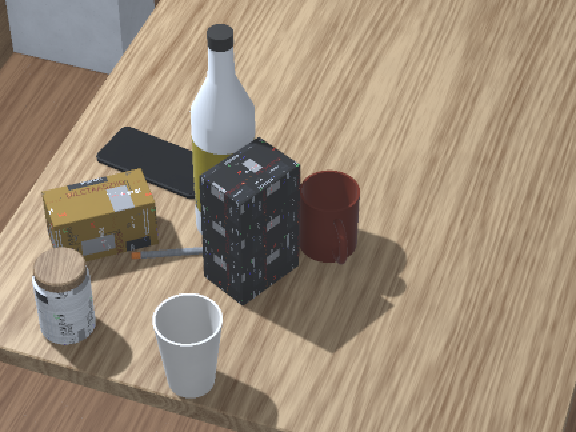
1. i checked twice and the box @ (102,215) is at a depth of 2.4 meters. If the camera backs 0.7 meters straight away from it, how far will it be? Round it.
3.1 meters.
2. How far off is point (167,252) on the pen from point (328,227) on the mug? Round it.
About 0.3 meters.
